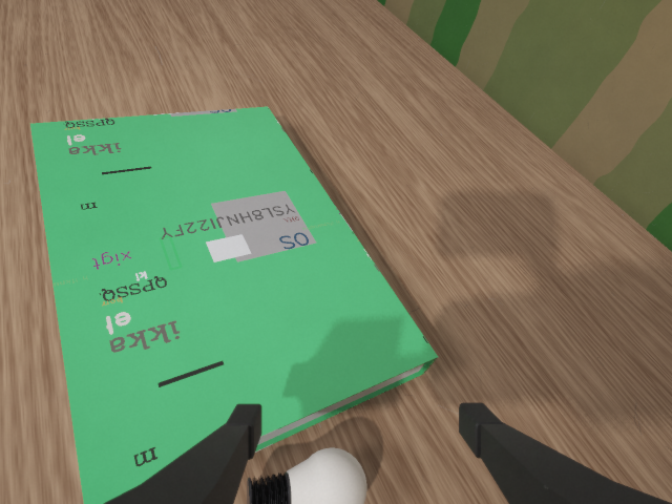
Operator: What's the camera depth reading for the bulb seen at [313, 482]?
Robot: 5.6 inches
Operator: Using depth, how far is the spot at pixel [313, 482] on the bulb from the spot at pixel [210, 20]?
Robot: 16.7 inches
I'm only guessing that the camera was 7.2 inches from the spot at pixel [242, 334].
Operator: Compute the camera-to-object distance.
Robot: 6.9 inches
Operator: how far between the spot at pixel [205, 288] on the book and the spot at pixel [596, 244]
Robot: 10.9 inches
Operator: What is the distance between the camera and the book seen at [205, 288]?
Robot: 7.3 inches
